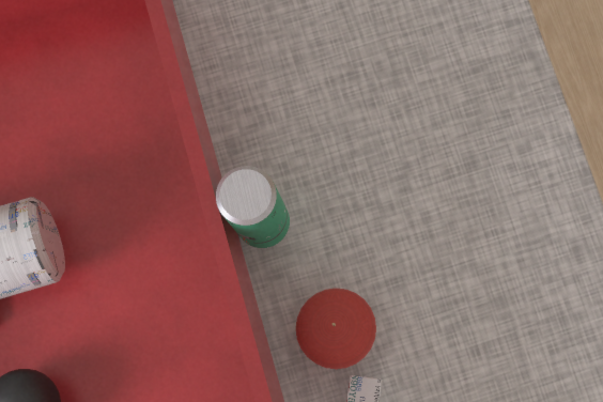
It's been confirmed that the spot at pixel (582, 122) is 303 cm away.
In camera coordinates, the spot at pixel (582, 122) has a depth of 303 cm.
